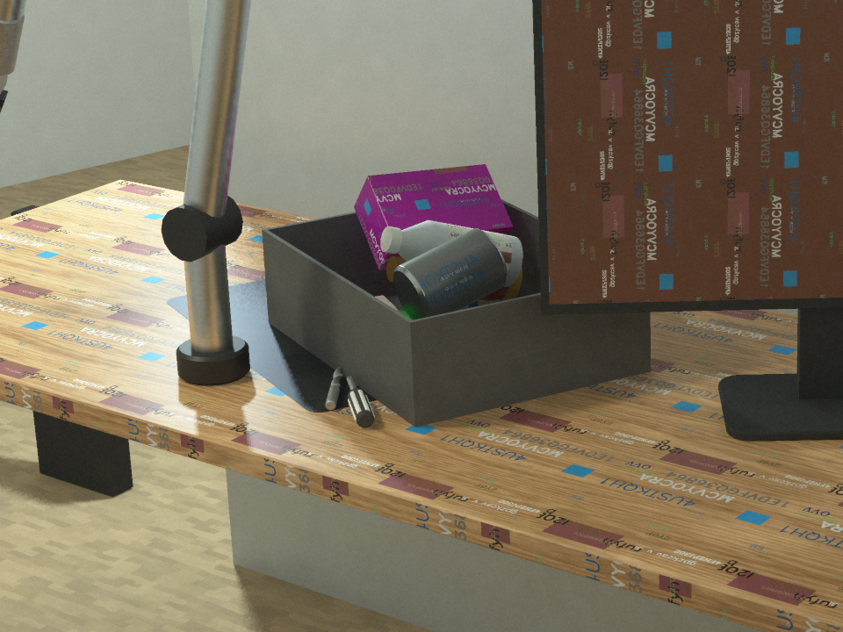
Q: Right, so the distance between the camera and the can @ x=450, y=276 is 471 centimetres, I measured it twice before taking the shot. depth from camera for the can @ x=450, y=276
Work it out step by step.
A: Depth ≈ 471.0 cm (as stated)
So the depth is 471.0 cm.
